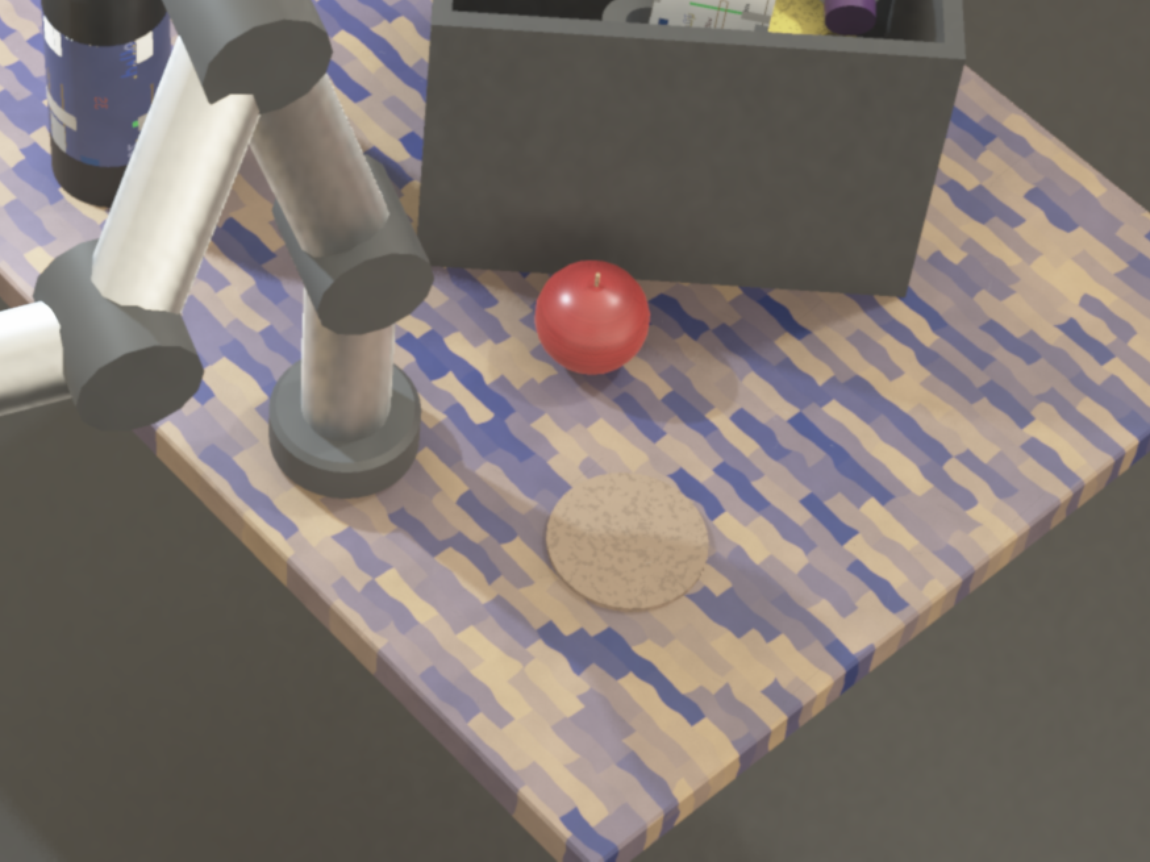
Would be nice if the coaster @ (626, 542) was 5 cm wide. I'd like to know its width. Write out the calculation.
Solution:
Depth ≈ 200.8 cm
Endpoints: (546, 542), (708, 542)
Span in the image = 708 − 546 = 162 px
Focal length ≈ 3490 px
Real span = depth × span in the image / focal length = 200.8 × 162 / 3490 = 9.3 cm
